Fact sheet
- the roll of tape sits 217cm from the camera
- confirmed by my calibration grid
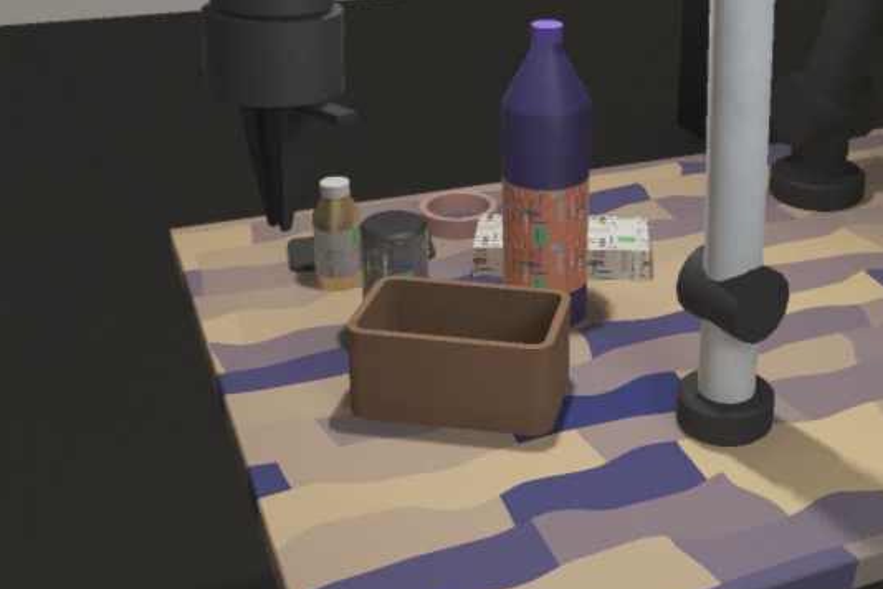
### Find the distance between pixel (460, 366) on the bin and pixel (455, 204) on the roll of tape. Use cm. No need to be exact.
It comes to 67cm.

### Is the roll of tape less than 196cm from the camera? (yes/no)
No

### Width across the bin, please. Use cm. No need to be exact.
27cm wide.

